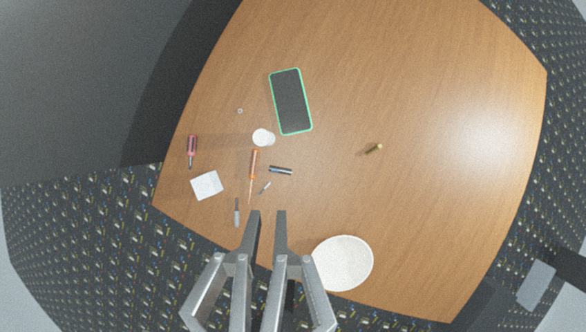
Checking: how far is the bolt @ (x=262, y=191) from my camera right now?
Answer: 51.1 cm
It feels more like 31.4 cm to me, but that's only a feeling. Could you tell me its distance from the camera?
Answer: 51.1 cm
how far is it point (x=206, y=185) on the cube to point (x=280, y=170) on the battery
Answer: 16.3 cm
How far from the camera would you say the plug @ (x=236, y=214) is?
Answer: 51.2 cm
